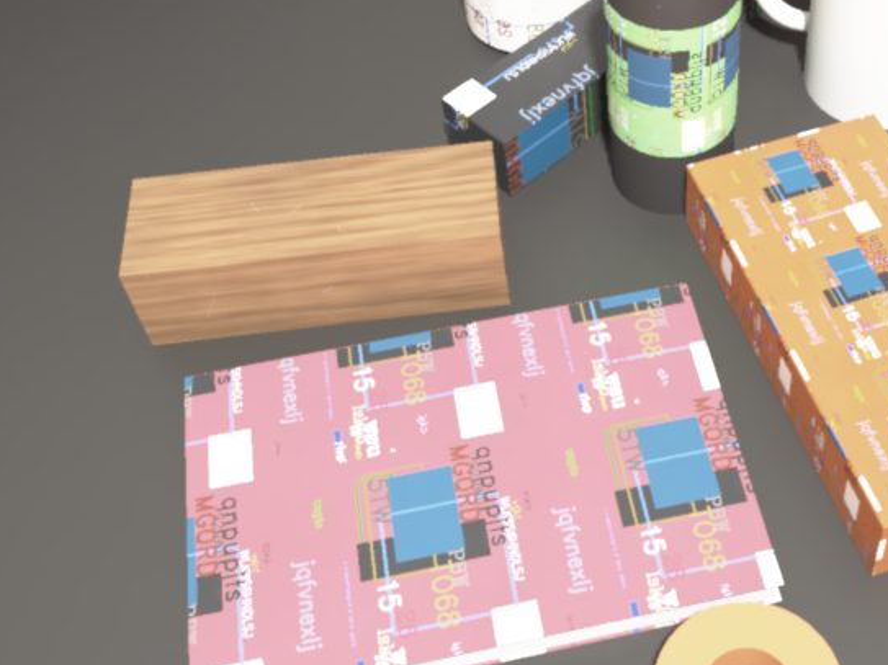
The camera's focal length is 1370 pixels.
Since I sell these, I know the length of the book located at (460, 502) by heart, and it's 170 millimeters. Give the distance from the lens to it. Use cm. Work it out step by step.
True size ~ 17.0 cm (as stated)
Edges: (189, 553), (734, 435)
Size in the image = sqrt((734 - 189)**2 + (553 - 435)**2) = 558 px
Depth = focal length * true size / size in the image = 1370 * 17.0 / 558 = 41.7 cm
